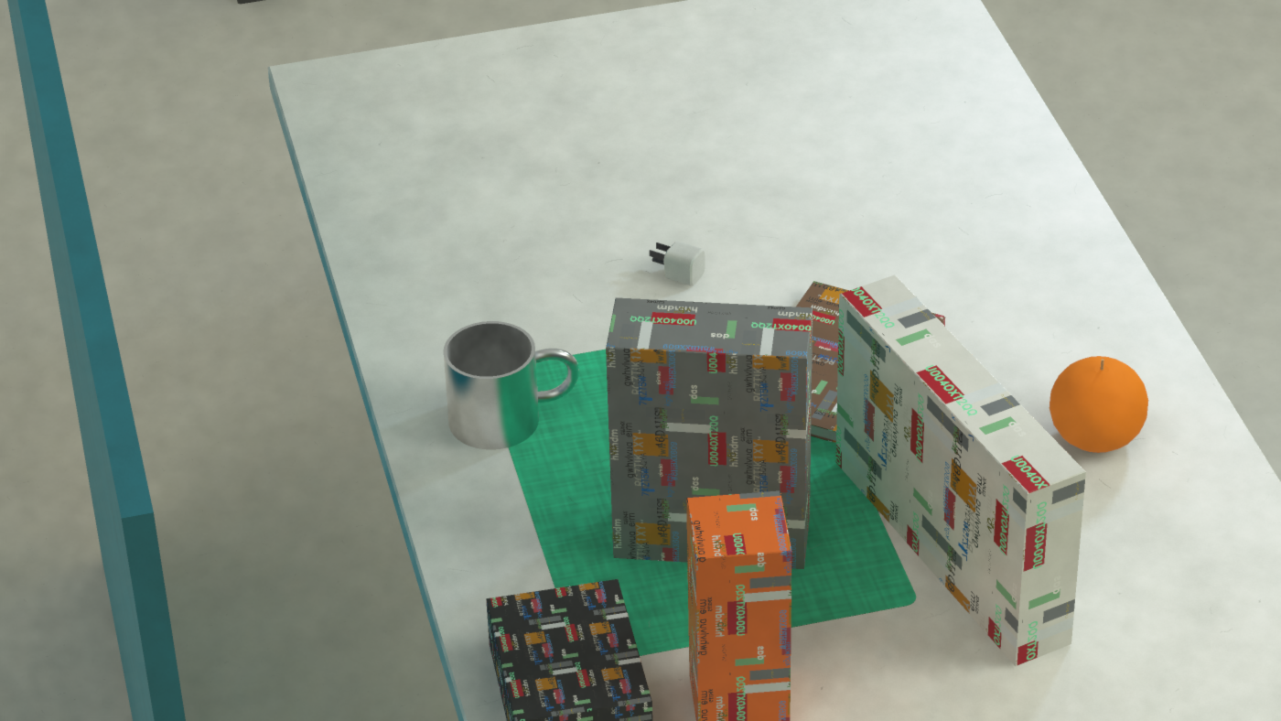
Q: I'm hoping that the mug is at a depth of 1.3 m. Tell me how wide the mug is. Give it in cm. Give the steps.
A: Depth: about 277.5 cm
Edge pixels: (447, 388), (577, 378)
Size in pixels = sqrt((577 - 447)^2 + (388 - 378)^2) = 130 px
Focal length: about 3290 px
Actual size = depth * size in pixels / focal length = 277.5 * 130 / 3290 = 11.0 cm
